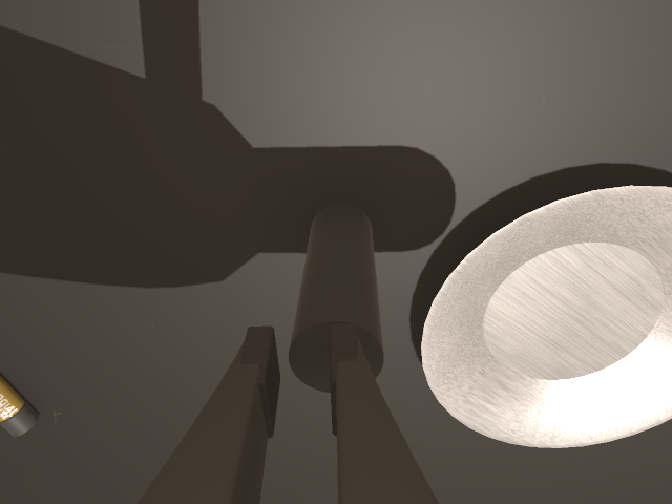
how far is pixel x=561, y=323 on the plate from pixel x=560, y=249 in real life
About 4.3 centimetres.
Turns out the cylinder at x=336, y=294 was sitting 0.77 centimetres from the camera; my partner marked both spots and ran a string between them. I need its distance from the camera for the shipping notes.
About 12.9 centimetres, going by the photo. Is 0.77 centimetres a typo?
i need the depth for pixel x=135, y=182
About 18.7 centimetres.
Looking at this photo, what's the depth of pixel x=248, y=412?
About 9 centimetres.
